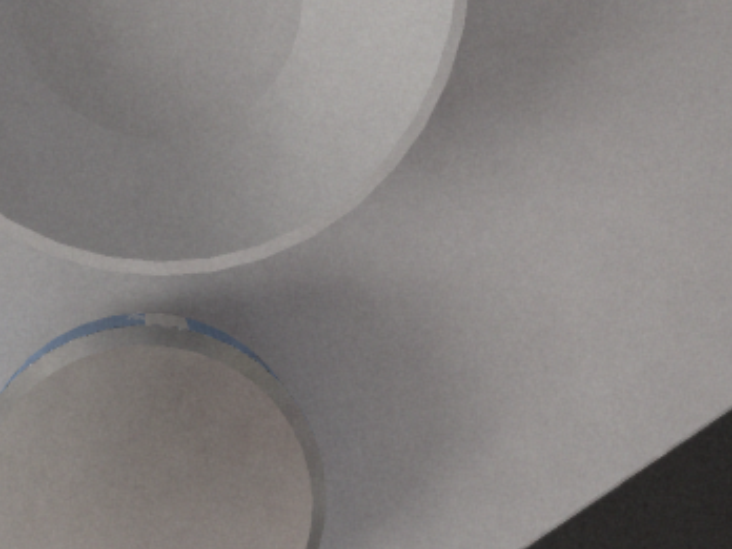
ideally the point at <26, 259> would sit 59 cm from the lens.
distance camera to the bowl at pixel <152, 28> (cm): 25.6
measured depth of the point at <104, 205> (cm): 24
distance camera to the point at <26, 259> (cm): 25.7
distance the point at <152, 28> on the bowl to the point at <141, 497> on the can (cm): 11.3
